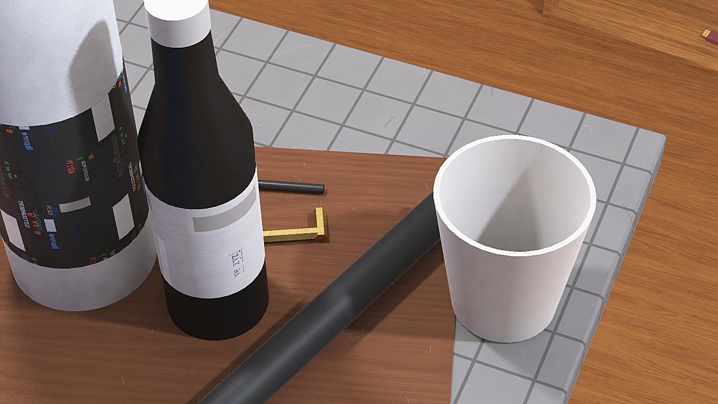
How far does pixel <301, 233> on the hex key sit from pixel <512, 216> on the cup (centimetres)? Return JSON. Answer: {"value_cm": 12.9}
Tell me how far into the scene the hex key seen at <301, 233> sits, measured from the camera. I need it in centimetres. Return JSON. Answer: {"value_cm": 87.8}
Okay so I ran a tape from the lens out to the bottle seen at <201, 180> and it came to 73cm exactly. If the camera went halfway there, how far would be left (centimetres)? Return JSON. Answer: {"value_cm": 36.5}
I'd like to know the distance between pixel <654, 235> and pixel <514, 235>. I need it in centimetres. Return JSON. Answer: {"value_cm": 118.8}
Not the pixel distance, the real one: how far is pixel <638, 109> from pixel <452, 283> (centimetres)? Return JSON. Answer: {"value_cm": 140.6}
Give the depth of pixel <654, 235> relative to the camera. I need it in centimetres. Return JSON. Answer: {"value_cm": 199.6}
